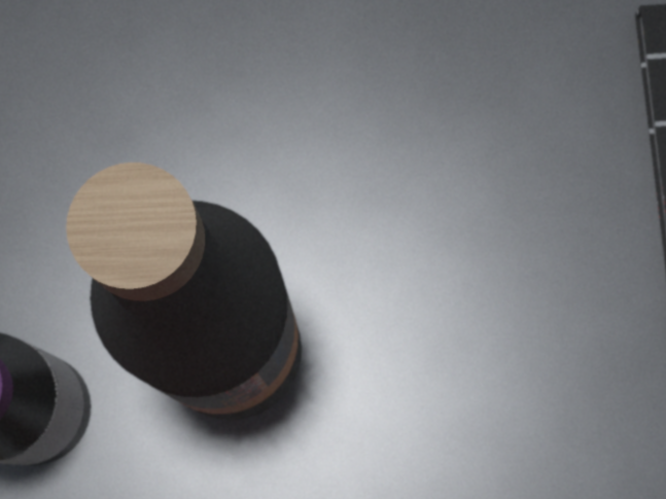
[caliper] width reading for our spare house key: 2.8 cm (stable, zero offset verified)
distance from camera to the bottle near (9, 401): 41 cm
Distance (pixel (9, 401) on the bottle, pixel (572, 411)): 23 cm
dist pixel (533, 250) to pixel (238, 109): 14 cm
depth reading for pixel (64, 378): 45 cm
